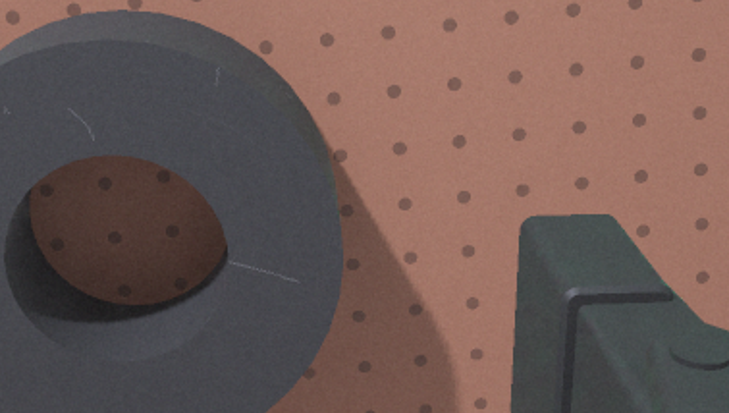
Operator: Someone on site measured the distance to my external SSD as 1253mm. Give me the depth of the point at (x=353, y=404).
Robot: 206mm
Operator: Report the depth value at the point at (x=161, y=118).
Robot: 167mm
